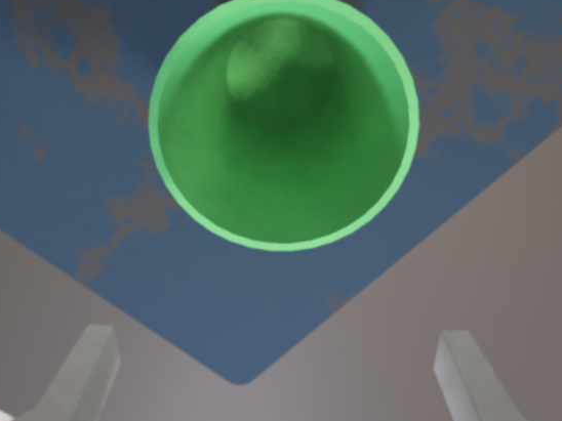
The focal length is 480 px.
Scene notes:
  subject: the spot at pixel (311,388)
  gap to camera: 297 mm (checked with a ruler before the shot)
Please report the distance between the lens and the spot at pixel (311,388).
297 mm
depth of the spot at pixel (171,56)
124 mm
